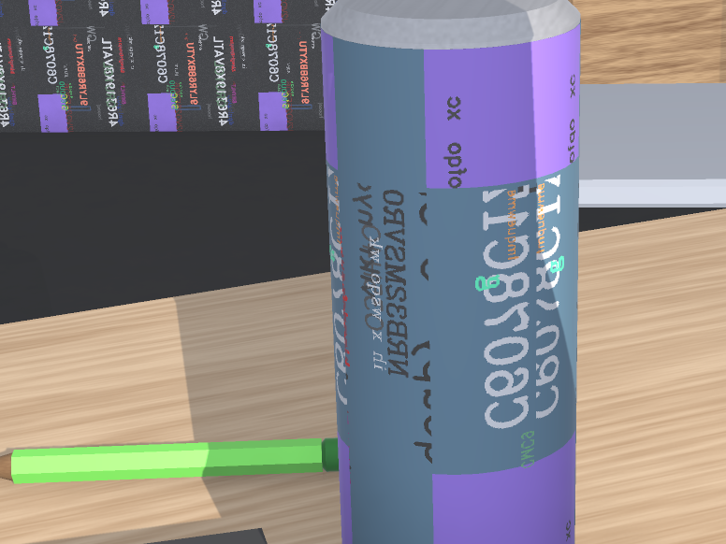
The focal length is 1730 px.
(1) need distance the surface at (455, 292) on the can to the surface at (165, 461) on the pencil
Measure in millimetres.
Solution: 130mm.
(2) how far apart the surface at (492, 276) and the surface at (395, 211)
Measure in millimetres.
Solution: 23mm.
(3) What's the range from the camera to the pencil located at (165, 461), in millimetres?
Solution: 446mm.
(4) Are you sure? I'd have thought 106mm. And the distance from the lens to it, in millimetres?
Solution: 446mm.
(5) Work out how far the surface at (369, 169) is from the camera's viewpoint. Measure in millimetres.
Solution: 344mm.
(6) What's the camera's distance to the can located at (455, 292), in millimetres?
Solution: 346mm.
